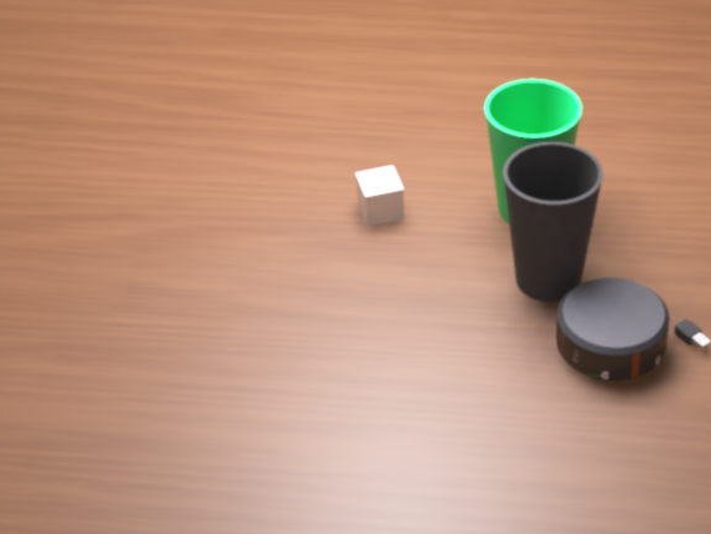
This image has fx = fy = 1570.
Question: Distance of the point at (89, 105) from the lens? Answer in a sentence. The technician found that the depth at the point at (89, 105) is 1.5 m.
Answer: The point at (89, 105) sits 1.5 m from the camera.

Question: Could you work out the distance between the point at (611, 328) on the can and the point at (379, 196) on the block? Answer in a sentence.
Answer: Taking depth into account, the point at (611, 328) on the can and the point at (379, 196) on the block are 0.248 m apart.

